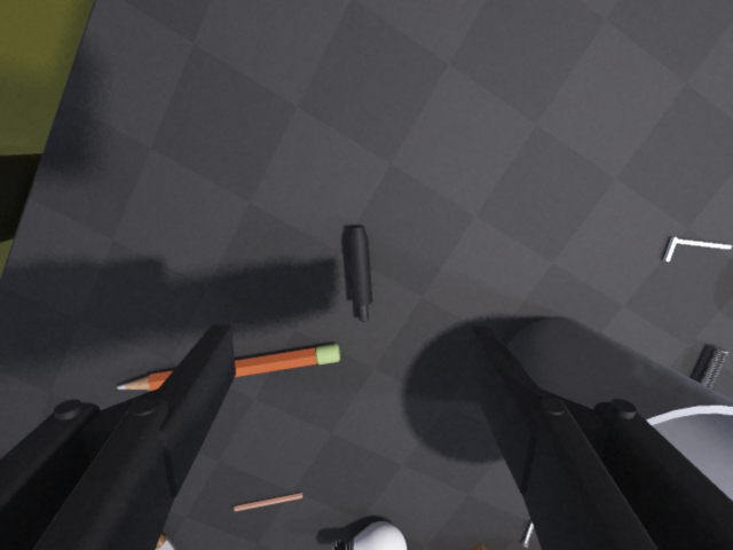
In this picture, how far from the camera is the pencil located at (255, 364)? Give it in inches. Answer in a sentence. The camera sees the pencil located at (255, 364) at a depth of 9 inches.
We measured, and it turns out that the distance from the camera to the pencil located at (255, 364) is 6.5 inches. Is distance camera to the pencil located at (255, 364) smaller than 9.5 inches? Yep
